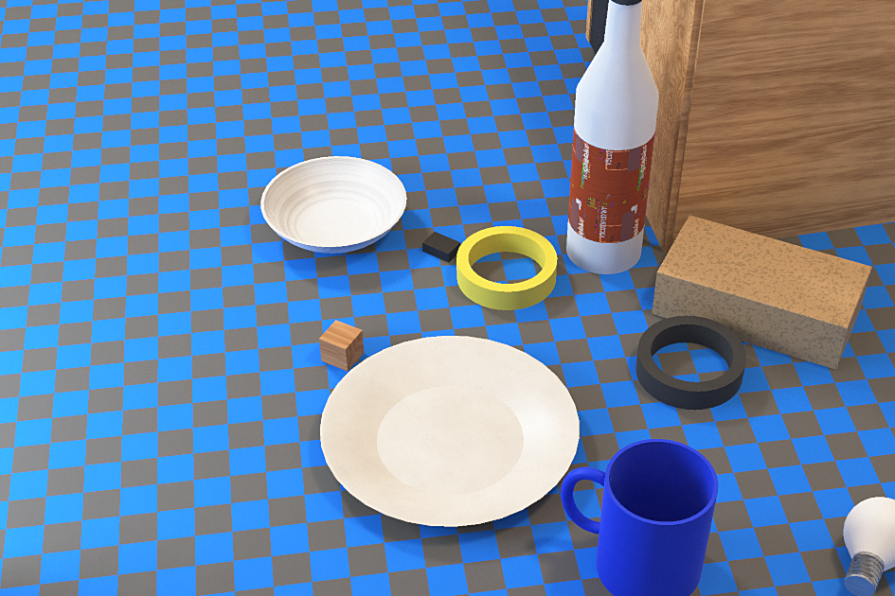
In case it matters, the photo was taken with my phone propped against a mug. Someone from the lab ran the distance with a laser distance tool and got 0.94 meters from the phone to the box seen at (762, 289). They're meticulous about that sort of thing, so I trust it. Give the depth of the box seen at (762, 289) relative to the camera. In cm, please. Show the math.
Distance from the camera = 94.0 cm (as stated)
Answer: 94.0 cm
